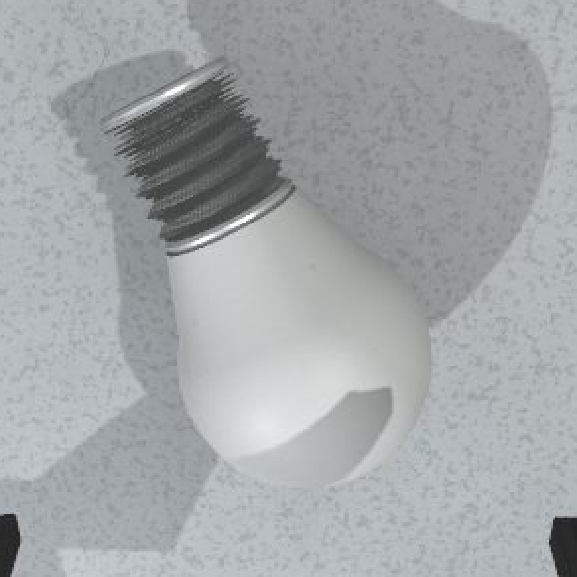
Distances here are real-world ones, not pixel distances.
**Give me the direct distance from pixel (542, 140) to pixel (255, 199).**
6.2 cm

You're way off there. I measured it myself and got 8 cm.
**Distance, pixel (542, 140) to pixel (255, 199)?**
8 cm

